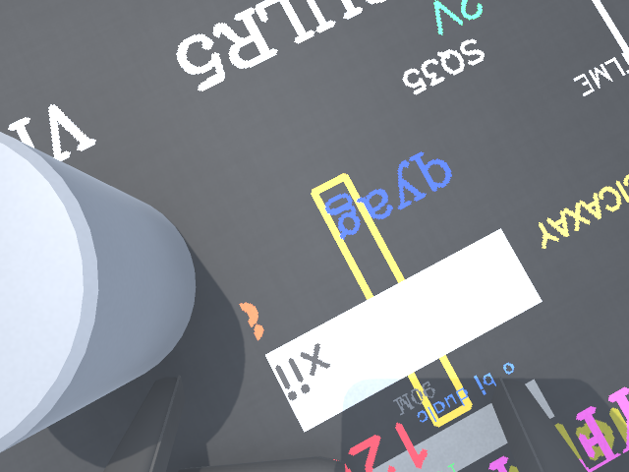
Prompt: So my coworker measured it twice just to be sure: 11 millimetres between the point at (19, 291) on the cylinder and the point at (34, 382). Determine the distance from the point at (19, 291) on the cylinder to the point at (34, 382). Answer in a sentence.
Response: The straight-line distance between the point at (19, 291) on the cylinder and the point at (34, 382) is 11 millimetres.

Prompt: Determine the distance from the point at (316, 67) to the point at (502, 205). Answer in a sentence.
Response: The Euclidean distance from the point at (316, 67) to the point at (502, 205) measures 56 millimetres.

